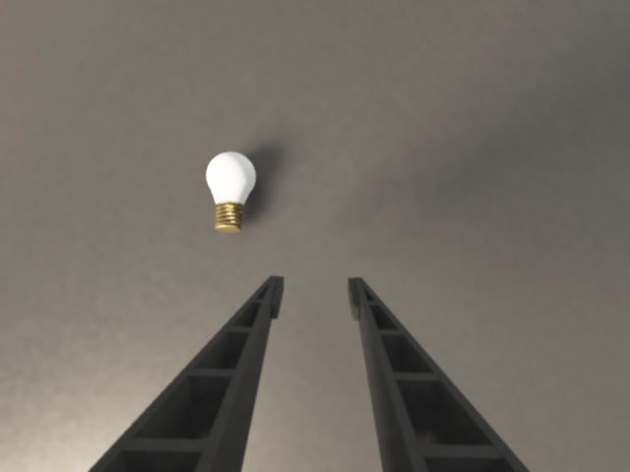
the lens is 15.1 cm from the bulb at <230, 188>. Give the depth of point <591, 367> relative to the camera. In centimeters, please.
14.6 cm.

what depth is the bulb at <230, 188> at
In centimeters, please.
15.1 cm.

